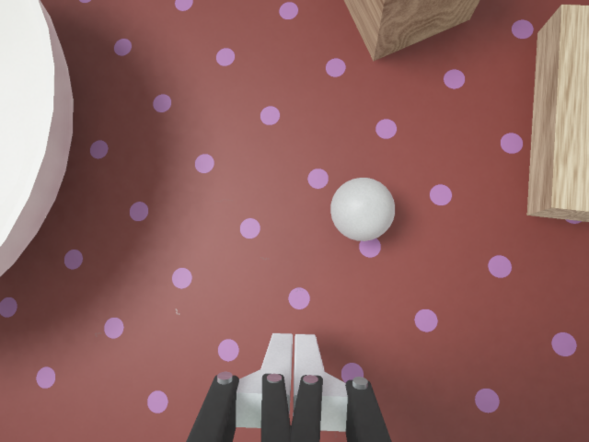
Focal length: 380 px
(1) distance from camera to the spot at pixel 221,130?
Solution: I'd say 19.5 centimetres.
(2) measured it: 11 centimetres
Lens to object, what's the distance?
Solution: From what you told me, 11 centimetres.
